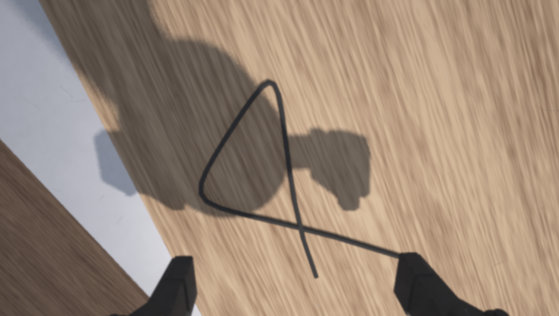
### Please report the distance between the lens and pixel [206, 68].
about 0.183 metres

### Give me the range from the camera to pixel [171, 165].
about 0.195 metres

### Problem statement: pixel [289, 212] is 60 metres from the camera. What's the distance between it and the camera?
60 metres can't be right. It looks like about 0.204 metres.

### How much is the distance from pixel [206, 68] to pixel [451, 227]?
about 0.203 metres

